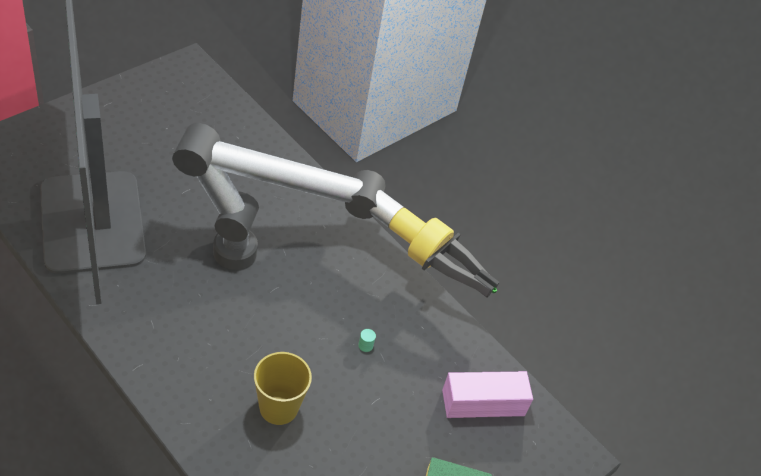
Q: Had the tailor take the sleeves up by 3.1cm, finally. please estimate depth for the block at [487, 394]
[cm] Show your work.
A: Actual size ≈ 14.3 cm
Endpoints: (443, 395), (531, 393)
Apparent size = √((531 − 443)² + (395 − 393)²) = 88 px
Focal length ≈ 1010 px
Distance from the camera = focal length × actual size / apparent size = 1010 × 14.3 / 88 = 164.1 cm
